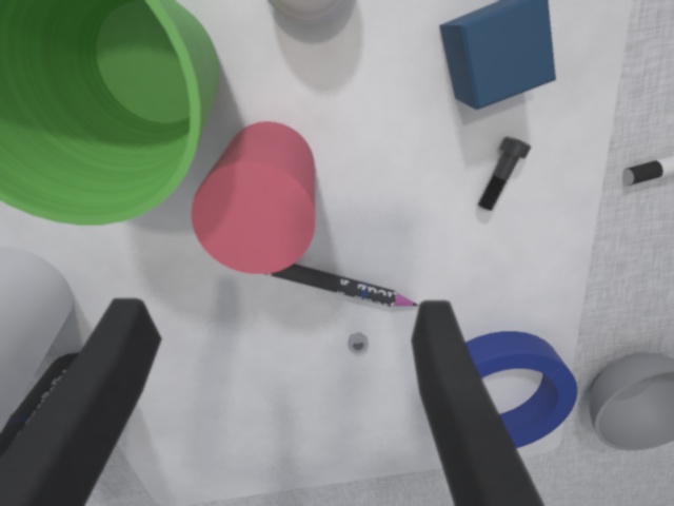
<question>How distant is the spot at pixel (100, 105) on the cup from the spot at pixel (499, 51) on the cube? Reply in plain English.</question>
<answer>It's about 18.5 centimetres.</answer>
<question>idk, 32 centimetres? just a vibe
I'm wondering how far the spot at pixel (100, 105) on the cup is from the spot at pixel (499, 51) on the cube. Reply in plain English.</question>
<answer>They're about 18.5 centimetres apart.</answer>
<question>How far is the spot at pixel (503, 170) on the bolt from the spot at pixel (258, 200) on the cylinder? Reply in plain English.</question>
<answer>Just about 14.2 centimetres.</answer>
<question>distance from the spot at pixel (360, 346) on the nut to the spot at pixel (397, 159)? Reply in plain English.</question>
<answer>About 13.6 centimetres, straight-line.</answer>
